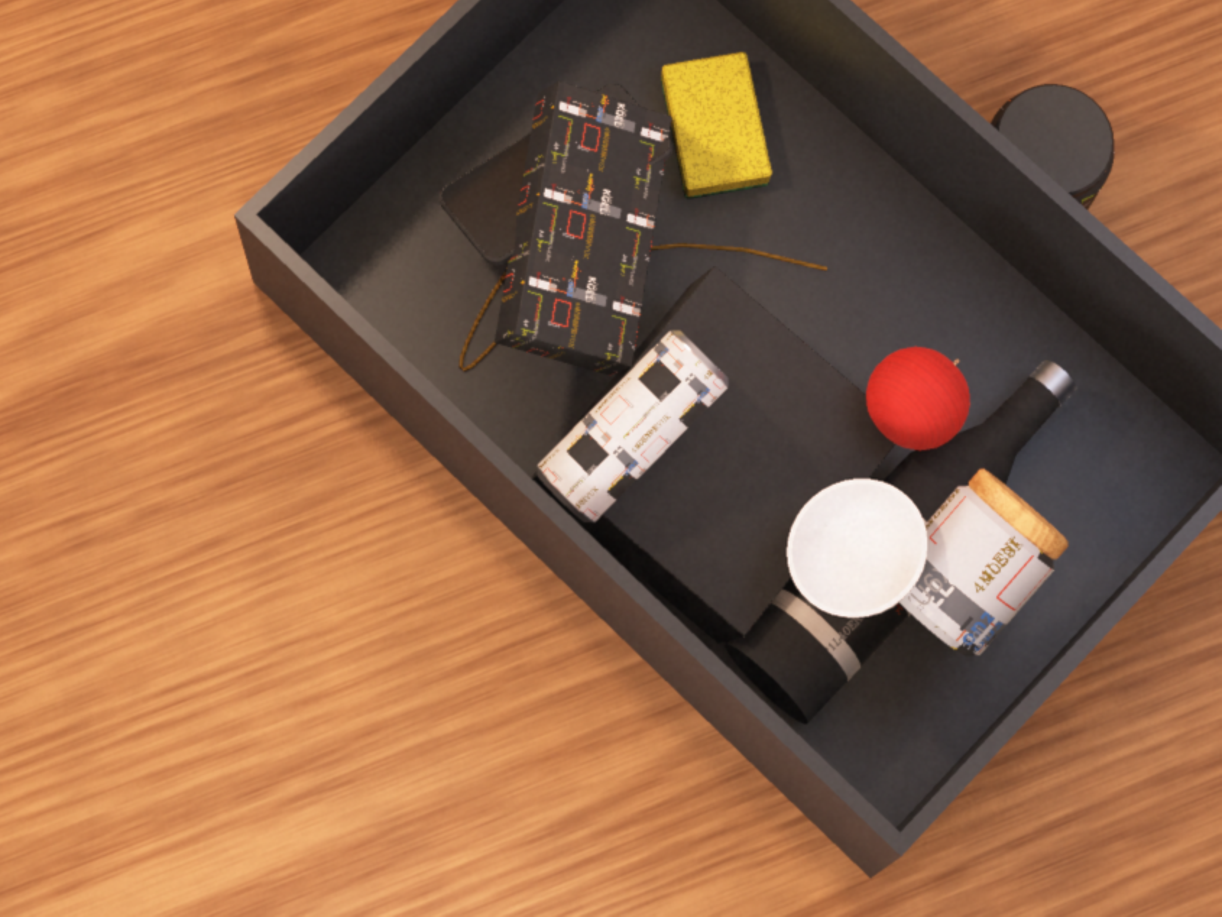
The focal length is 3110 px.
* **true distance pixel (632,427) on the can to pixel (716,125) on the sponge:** 30 cm.
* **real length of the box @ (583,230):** 19 cm.
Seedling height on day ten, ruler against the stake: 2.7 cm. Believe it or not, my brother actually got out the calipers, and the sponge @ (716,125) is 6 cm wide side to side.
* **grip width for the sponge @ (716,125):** 6 cm.
